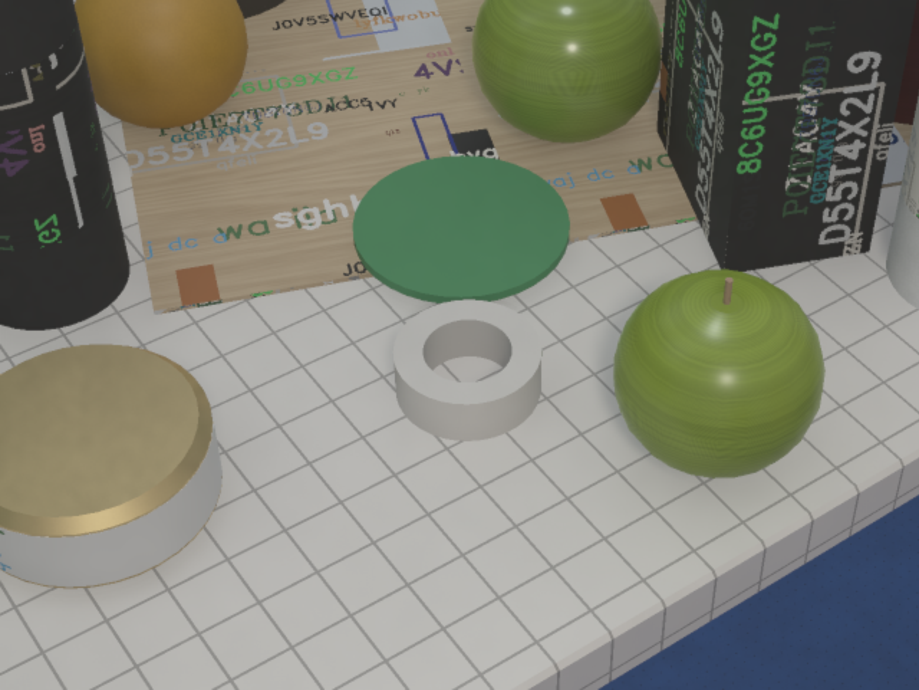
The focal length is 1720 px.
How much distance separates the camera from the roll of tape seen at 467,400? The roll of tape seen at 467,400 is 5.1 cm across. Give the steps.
Actual size ≈ 5.1 cm (given)
Edges: (395, 370), (540, 370)
Size in the image = 540 − 395 = 145 px
Distance from the camera = focal length × actual size / size in the image = 1720 × 5.1 / 145 = 60.5 cm
